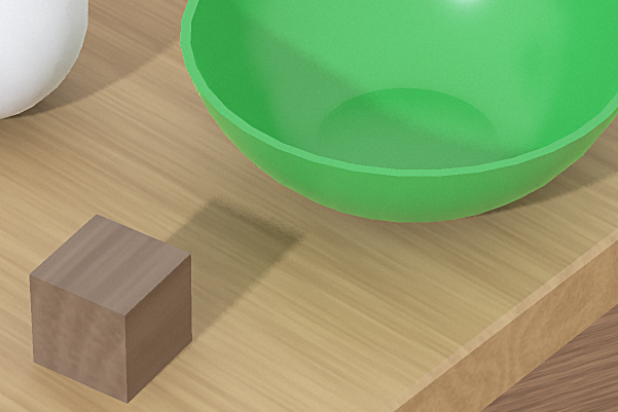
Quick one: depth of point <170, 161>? 41 inches
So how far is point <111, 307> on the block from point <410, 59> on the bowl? 7 inches
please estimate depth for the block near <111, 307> 37 inches
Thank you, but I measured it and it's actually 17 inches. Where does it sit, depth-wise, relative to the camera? 17 inches
